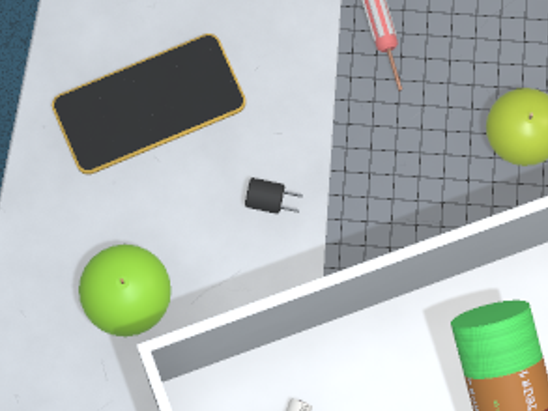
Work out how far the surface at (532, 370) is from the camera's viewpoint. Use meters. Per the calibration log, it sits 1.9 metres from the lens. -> 1.9 metres
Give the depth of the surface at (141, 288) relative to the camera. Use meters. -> about 1.99 metres
